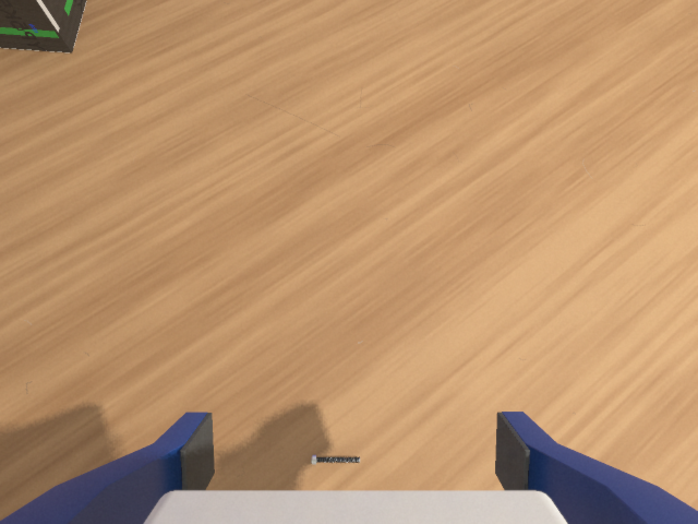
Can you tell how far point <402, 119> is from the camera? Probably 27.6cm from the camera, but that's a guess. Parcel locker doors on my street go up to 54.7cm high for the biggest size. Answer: 27.2cm.
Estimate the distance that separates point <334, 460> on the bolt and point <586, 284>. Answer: roughly 16.7cm
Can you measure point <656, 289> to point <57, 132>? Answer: It comes to 35.4cm.
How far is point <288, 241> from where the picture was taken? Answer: That's 24.1cm.
